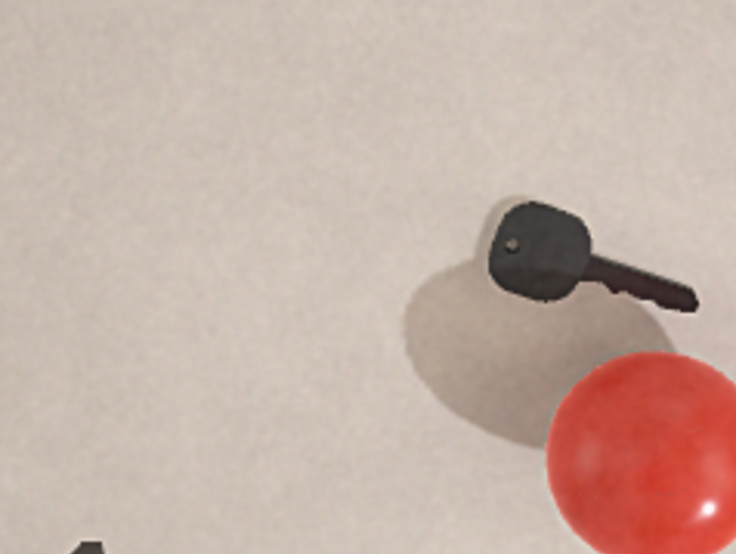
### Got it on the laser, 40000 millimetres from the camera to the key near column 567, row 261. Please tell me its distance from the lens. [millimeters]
I think there's been a mix-up: it looks like 226 millimetres, not 40000 millimetres.

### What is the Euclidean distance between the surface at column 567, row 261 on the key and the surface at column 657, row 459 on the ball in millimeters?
58 millimetres

